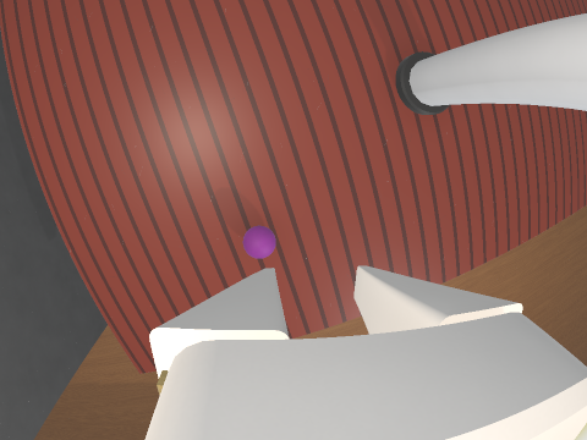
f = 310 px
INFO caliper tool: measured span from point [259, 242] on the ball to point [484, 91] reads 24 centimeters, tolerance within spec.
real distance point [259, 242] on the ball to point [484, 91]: 24 centimeters
